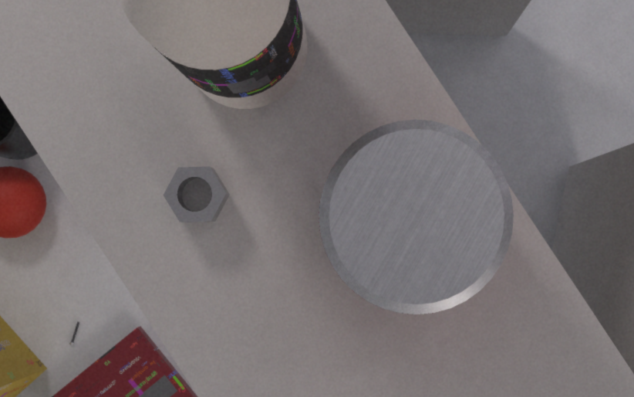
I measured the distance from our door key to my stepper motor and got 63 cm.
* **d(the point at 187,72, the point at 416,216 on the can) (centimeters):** 11
